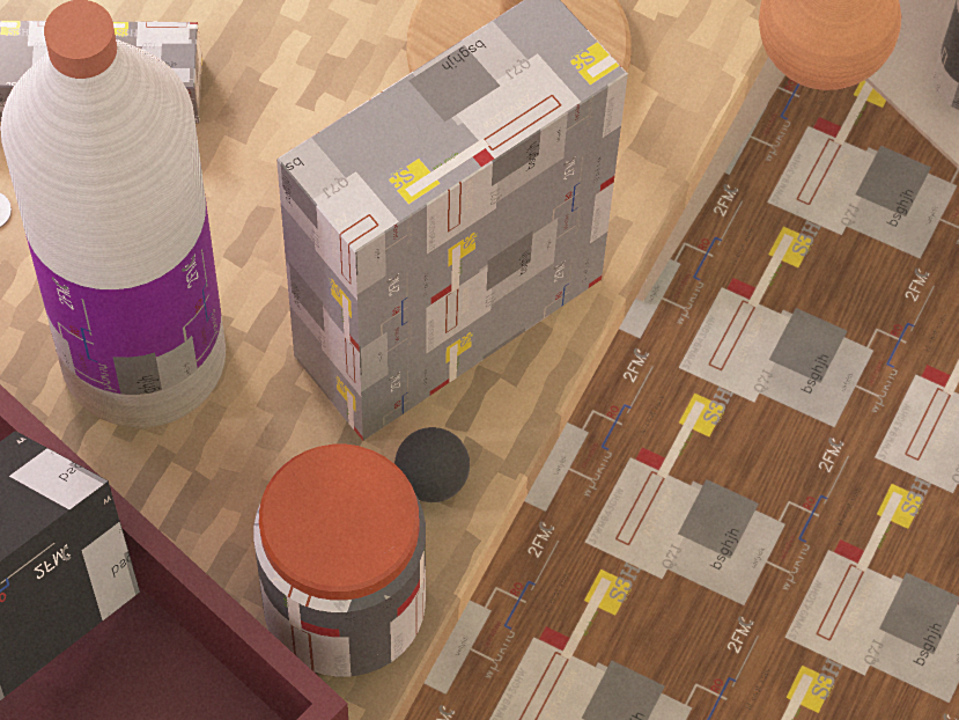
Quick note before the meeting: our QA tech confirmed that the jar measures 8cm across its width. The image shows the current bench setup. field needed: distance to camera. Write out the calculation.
Physical size = 8.0 cm (given)
Endpoints: (257, 560), (425, 560)
Size in the image = 425 − 257 = 168 px
Focal length ≈ 2820 px
Depth = focal length × physical size ÷ size in the image = 2820 × 8.0 ÷ 168 = 134.3 cm
